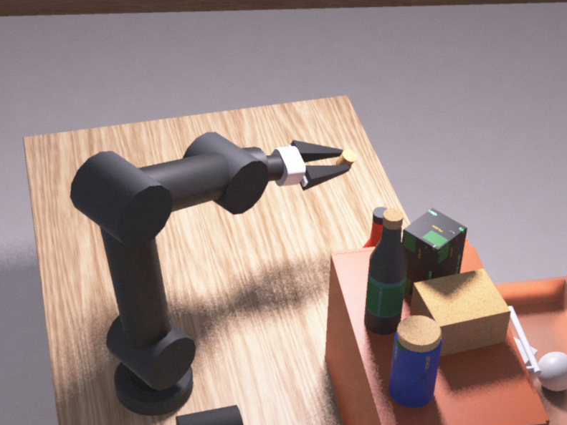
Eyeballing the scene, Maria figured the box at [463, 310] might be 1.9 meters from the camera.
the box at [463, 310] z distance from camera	1.8 meters
